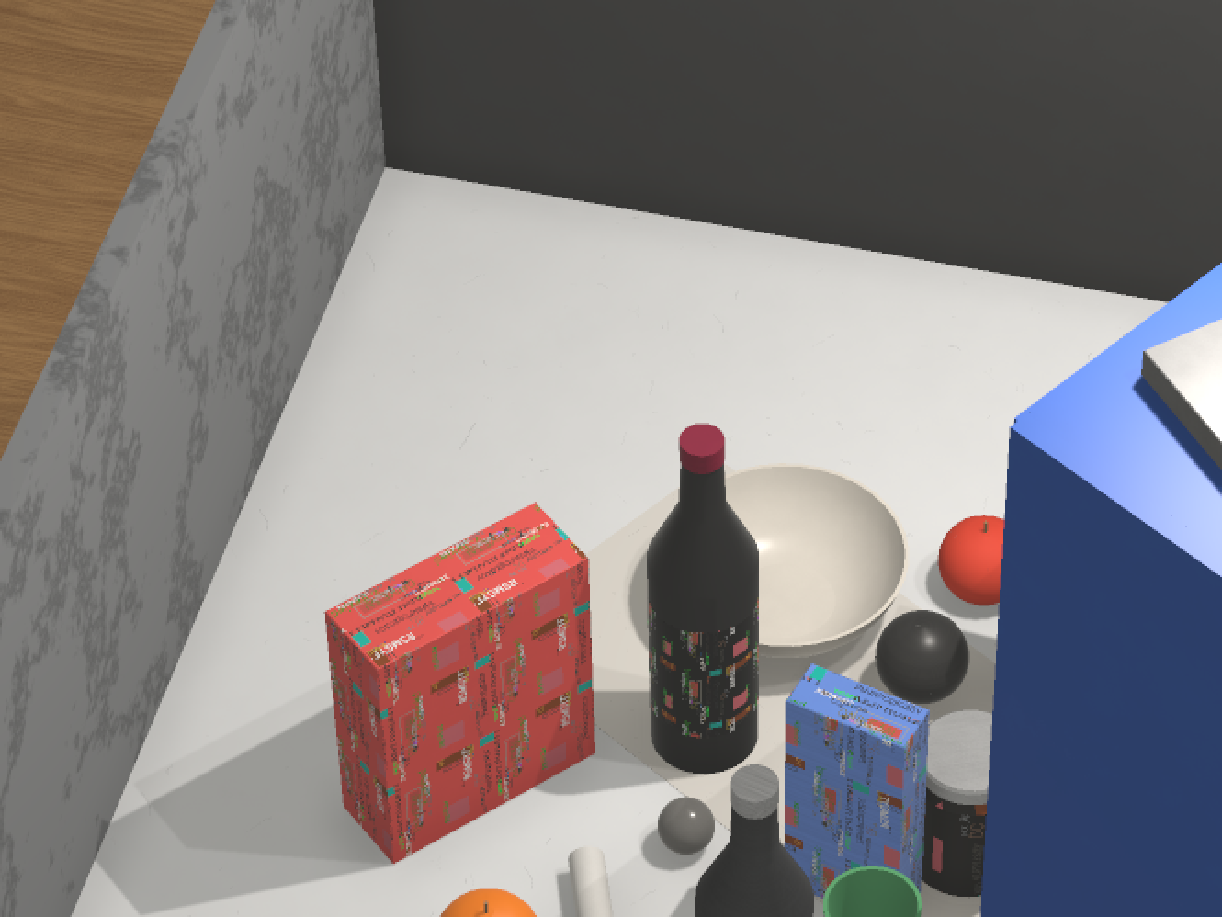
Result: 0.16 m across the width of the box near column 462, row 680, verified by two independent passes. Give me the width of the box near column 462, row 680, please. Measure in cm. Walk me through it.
True span ≈ 16.0 cm, as given
There's nothing to calculate: the width is 16.0 cm.
